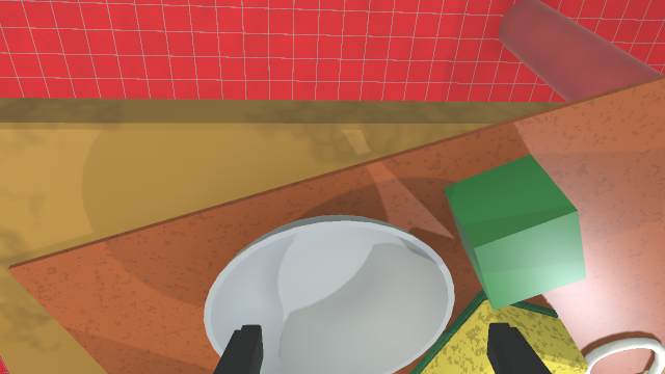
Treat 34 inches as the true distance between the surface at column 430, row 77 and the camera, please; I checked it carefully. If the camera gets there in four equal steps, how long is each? 8.5 inches
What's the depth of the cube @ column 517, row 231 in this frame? approximately 7.6 inches
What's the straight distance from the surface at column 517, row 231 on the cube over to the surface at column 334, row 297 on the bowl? approximately 4.1 inches
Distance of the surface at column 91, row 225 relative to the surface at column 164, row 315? approximately 2.5 inches
